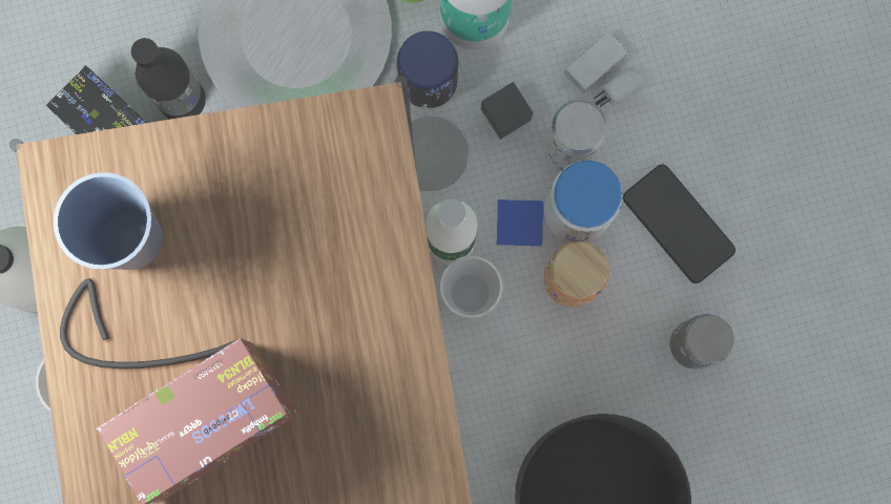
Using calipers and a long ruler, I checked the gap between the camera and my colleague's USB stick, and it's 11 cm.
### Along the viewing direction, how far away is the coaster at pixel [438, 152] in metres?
1.8m

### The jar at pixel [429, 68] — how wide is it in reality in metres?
0.07m

